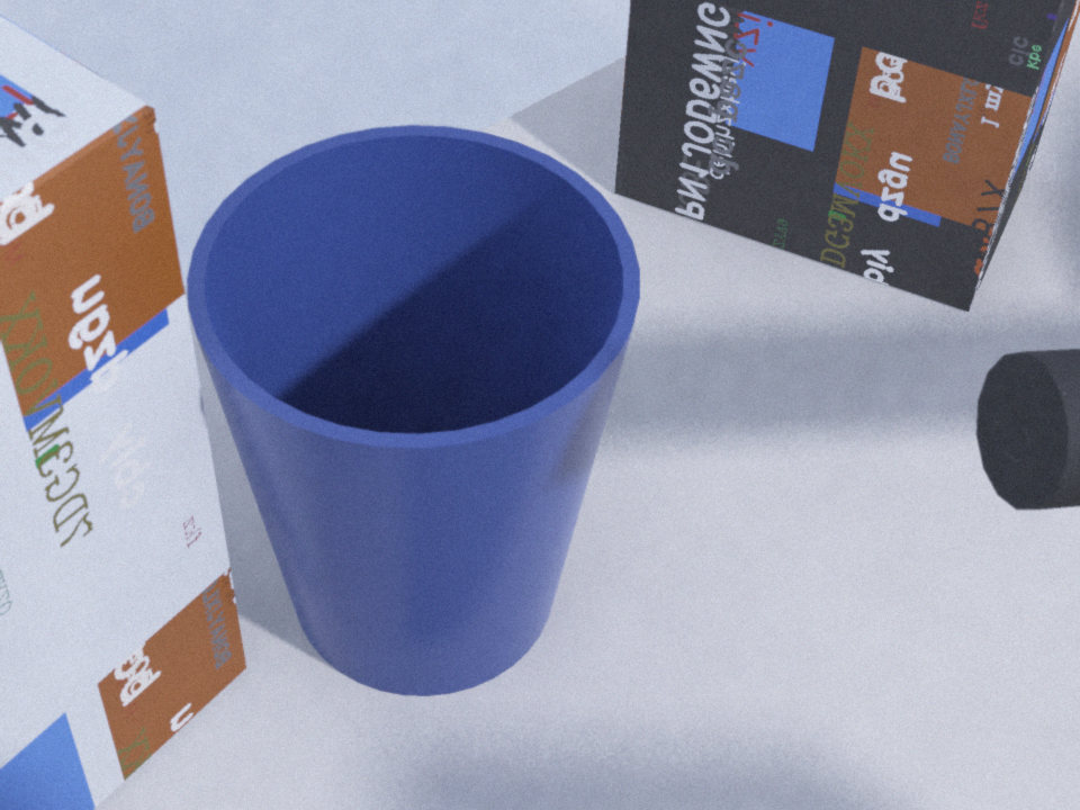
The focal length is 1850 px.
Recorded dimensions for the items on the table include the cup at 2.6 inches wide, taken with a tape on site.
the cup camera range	13.4 inches
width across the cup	2.6 inches
